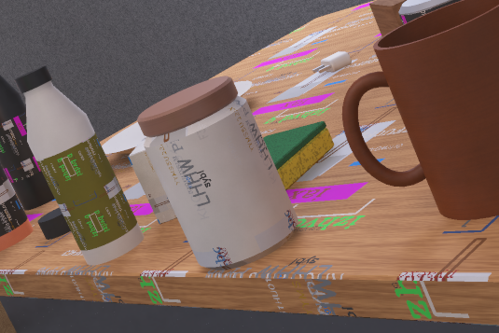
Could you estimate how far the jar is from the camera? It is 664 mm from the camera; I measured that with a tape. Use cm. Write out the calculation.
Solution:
Distance ~ 66.4 cm, as given
There's nothing to calculate: the depth is 66.4 cm.
